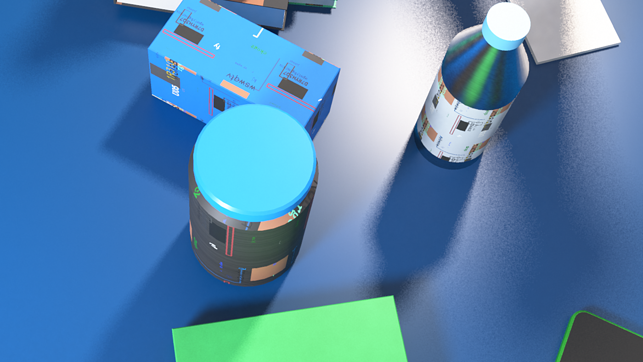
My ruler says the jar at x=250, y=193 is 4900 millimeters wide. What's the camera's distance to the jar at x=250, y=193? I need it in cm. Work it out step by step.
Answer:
4900 millimeters can't be right, so I'll go by the picture.
True span ≈ 8.3 cm
Edges: (189, 196), (314, 193)
Apparent span = √((314 − 189)² + (196 − 193)²) = 125 px
Focal length ≈ 1020 px
Distance = focal length × true span / apparent span = 1020 × 8.3 / 125 = 67.7 cm
